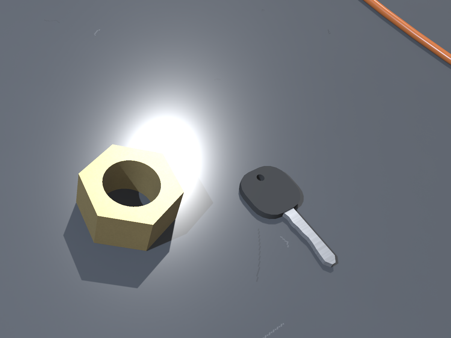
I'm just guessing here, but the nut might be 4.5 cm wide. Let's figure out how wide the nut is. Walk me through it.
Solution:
Depth ≈ 25.8 cm
Edges: (77, 189), (179, 205)
Apparent span = √((179 - 77)² + (205 - 189)²) = 103 px
Focal length ≈ 610 px
Physical span = depth × apparent span / focal length = 25.8 × 103 / 610 = 4.4 cm
